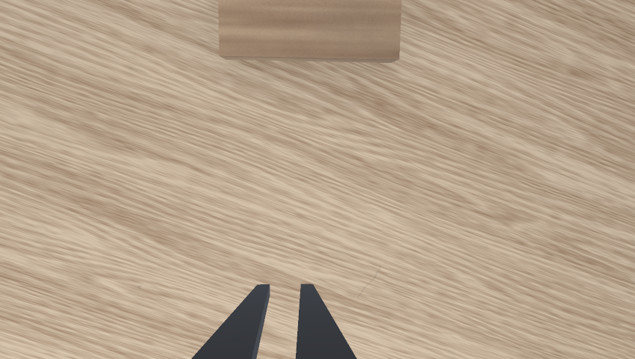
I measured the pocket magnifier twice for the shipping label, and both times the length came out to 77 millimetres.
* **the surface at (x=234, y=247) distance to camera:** 269 millimetres
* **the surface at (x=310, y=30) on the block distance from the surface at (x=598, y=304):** 229 millimetres
